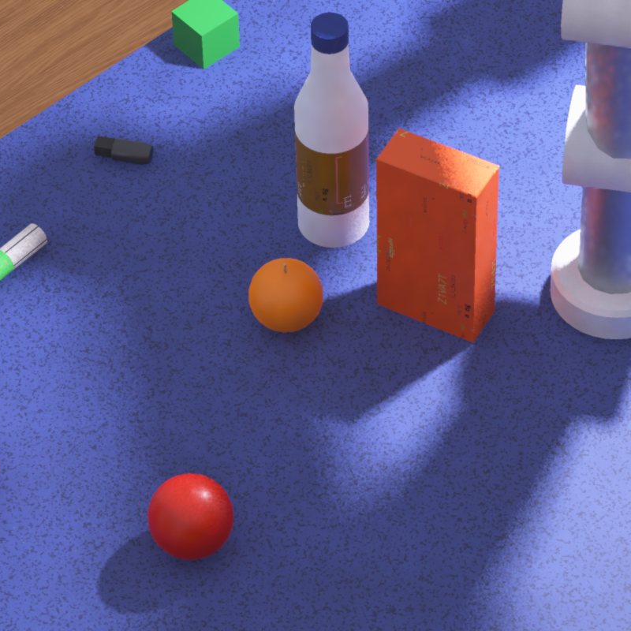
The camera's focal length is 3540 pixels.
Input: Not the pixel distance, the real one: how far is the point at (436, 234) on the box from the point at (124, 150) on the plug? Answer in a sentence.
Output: Measured point to point, the point at (436, 234) on the box and the point at (124, 150) on the plug are 1.1ft apart.
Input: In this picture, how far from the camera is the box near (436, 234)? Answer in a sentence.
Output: The distance between the lens and the box near (436, 234) is 9.2ft.
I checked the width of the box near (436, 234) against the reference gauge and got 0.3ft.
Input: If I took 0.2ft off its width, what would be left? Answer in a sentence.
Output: That would be 0.1ft.
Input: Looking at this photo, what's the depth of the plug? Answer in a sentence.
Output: Along the camera's viewing axis, the plug is 9.4ft out.
